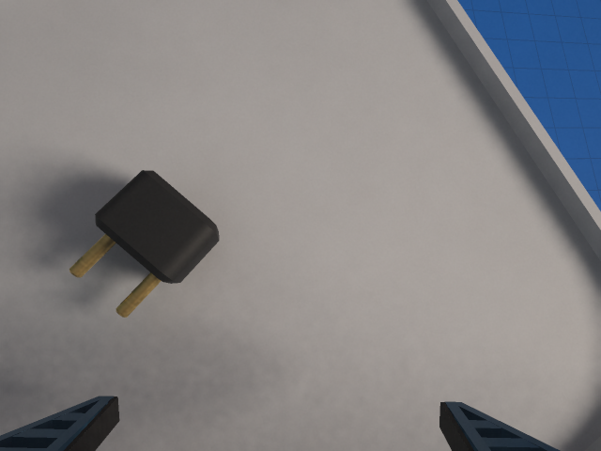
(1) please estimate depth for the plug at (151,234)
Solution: About 0.105 m.
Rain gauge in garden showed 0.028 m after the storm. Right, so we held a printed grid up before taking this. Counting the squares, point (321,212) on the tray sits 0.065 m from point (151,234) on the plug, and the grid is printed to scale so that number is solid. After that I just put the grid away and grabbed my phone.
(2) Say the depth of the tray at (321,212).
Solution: About 0.143 m.
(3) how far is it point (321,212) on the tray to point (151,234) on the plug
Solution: 0.065 m.
